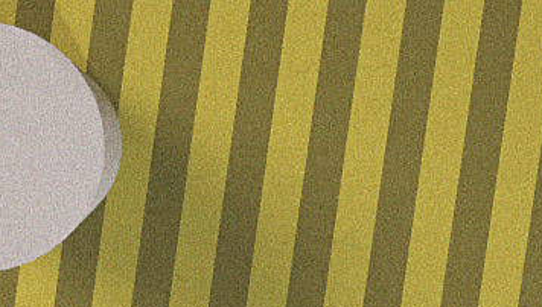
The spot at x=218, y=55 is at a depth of 27cm.
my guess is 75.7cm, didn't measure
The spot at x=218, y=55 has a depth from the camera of 27cm.
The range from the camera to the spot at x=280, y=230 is 27.3cm.
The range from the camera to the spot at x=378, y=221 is 27.7cm.
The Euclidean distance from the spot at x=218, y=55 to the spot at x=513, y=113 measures 8.7cm.
